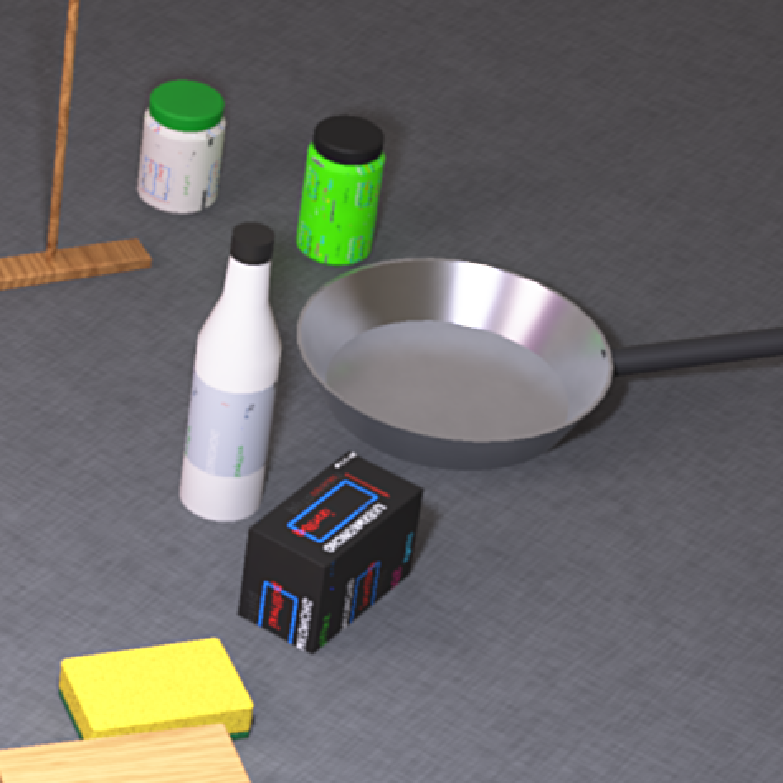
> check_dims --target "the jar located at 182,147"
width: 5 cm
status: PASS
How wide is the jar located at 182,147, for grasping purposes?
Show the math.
Physical span = 5.0 cm, as given
So the width is 5.0 cm.
